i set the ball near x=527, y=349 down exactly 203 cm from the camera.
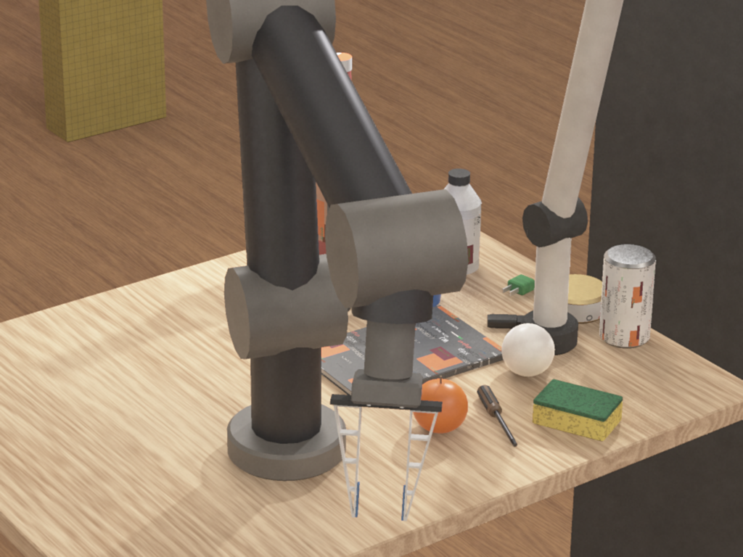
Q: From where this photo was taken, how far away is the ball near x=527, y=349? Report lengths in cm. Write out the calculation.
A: Distance from the camera = 203.0 cm (given)
No estimate is needed, so the answer is 203.0 cm.
